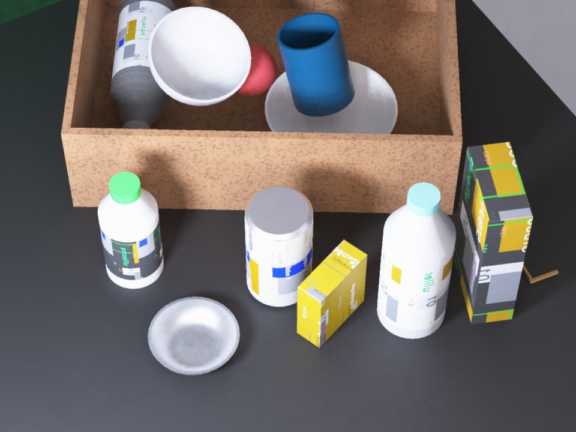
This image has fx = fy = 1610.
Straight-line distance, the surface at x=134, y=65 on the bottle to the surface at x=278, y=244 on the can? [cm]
31 centimeters
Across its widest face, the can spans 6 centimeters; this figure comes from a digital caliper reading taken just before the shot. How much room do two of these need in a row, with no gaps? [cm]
12 centimeters
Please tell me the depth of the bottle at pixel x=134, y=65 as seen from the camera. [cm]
162 centimeters
